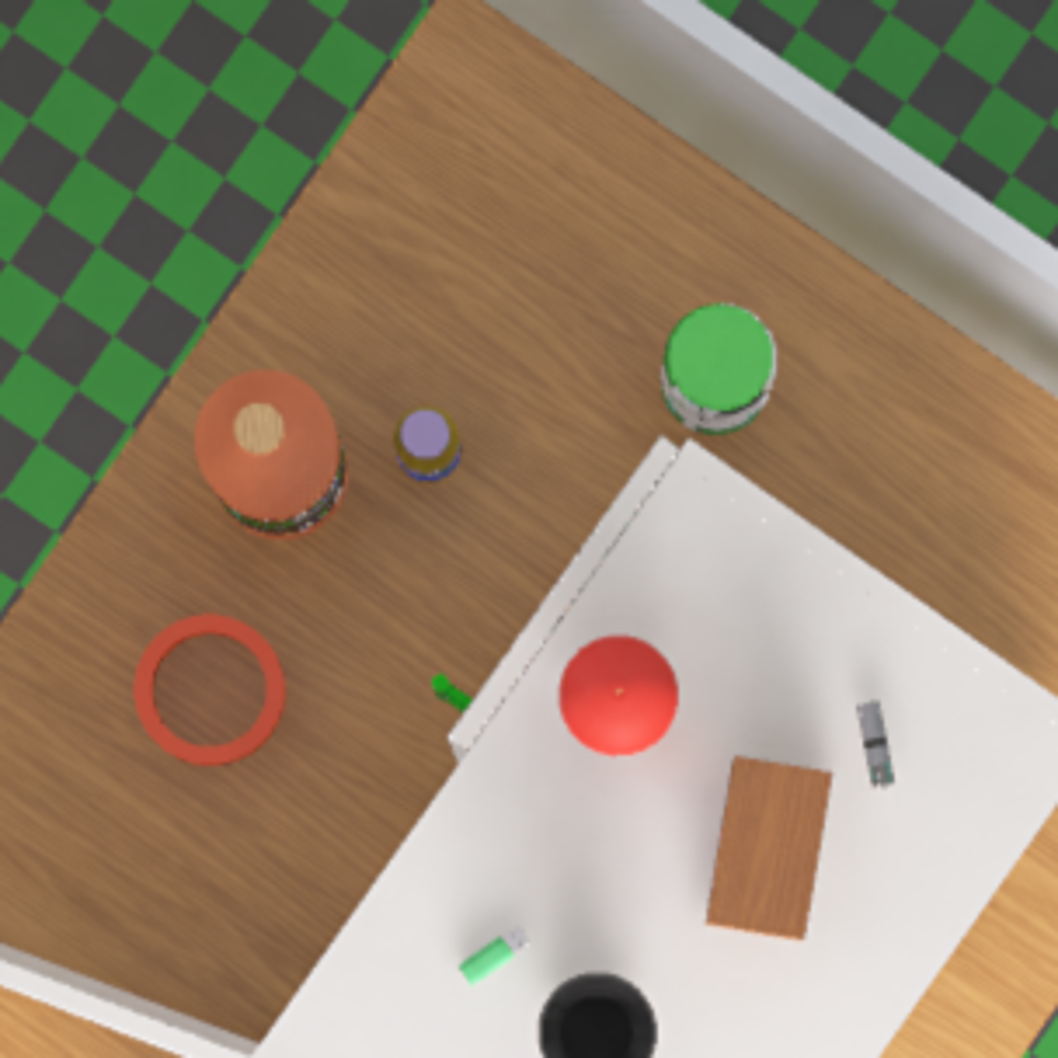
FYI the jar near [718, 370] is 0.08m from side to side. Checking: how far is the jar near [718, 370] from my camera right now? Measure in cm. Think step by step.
Actual size = 8.0 cm (given)
Endpoints: (662, 368), (774, 368)
Size in pixels = 774 - 662 = 112 px
Focal length ≈ 6180 px
Distance = focal length · actual size / size in pixels = 6180 · 8.0 / 112 = 441.4 cm
